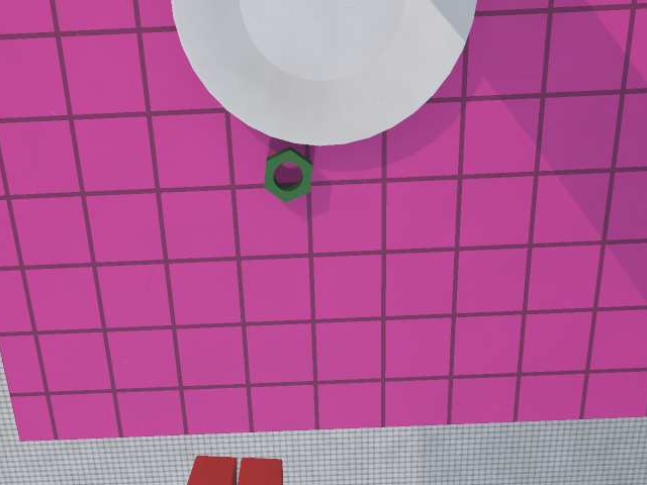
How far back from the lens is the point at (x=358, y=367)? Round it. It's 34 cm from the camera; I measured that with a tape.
34 cm.
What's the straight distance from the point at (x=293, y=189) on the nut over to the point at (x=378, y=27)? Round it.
9 cm.
